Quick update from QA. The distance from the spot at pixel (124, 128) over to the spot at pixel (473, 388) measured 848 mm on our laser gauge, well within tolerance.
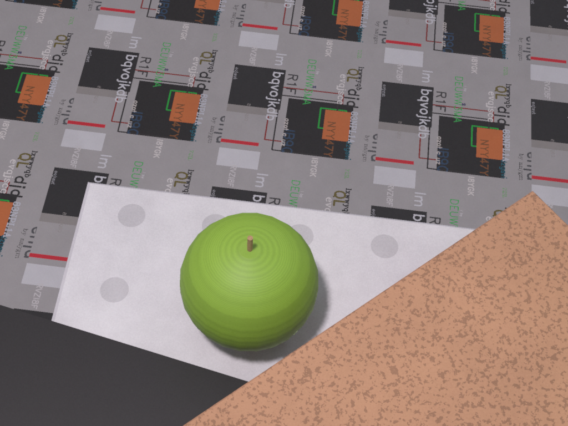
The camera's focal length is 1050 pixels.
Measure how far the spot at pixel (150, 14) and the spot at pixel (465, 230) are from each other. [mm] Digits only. 847
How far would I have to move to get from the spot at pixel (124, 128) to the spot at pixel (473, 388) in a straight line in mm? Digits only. 848
